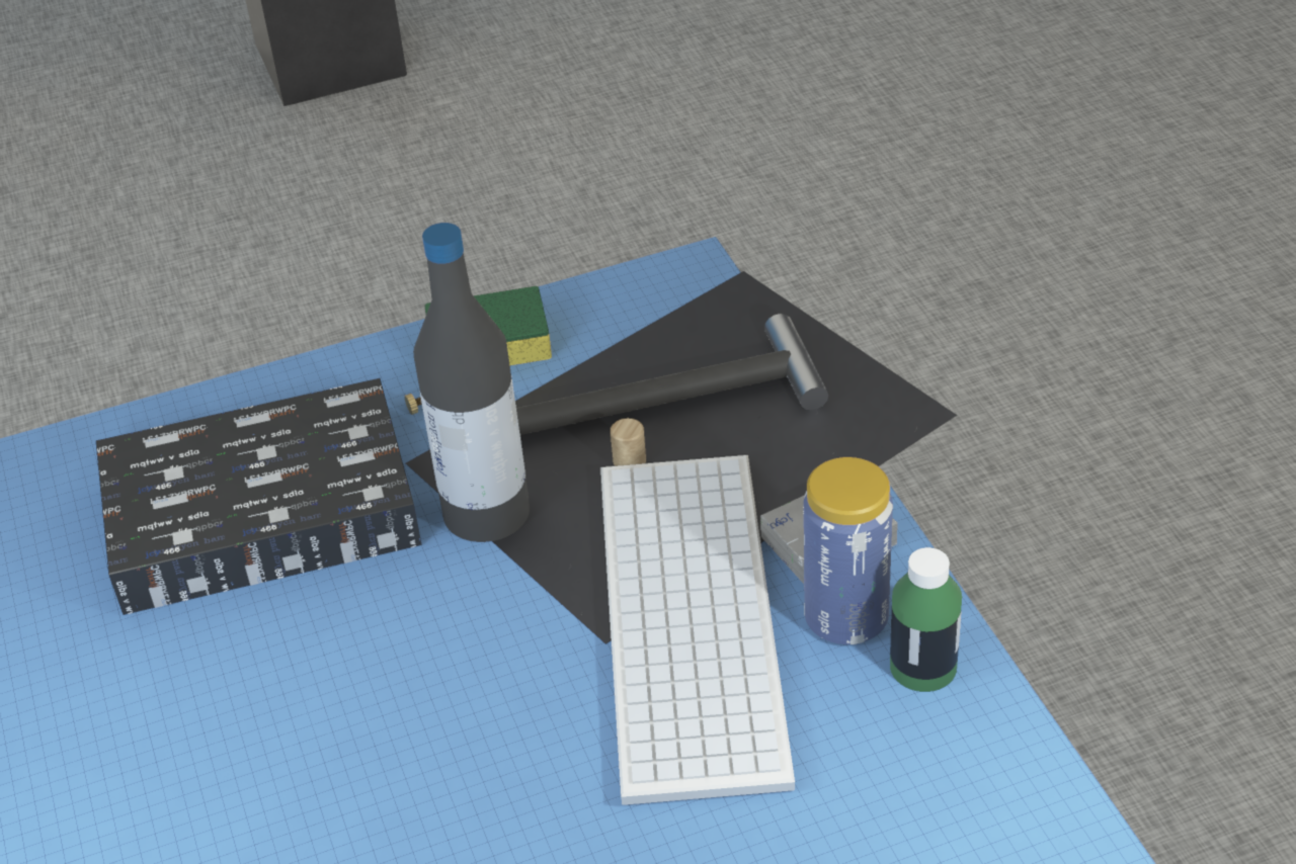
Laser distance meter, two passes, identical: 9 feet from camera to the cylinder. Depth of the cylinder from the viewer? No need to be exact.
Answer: According to the information above, 9 feet.
